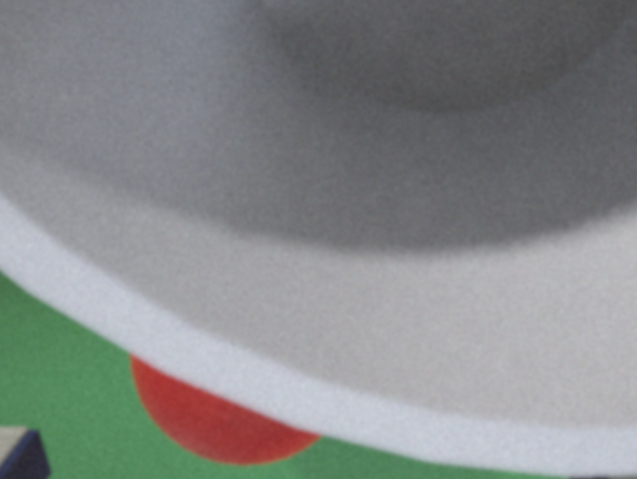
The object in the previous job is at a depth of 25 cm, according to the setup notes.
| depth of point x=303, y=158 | 6 cm |
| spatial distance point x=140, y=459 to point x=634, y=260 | 14 cm |
